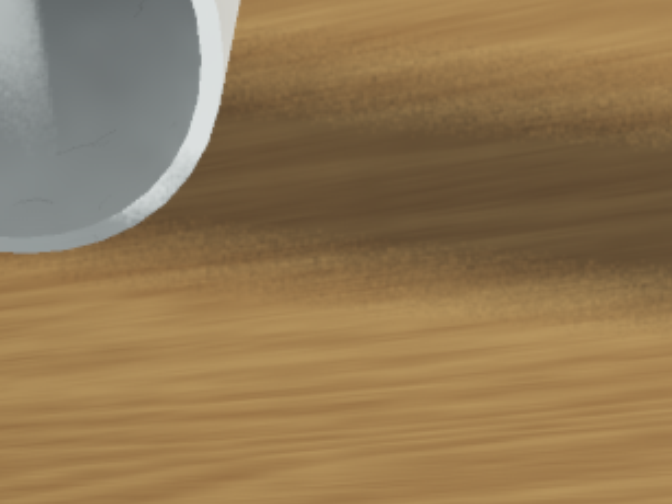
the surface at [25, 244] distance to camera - 182 mm
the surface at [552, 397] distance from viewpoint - 330 mm
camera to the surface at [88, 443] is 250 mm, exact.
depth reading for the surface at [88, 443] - 250 mm
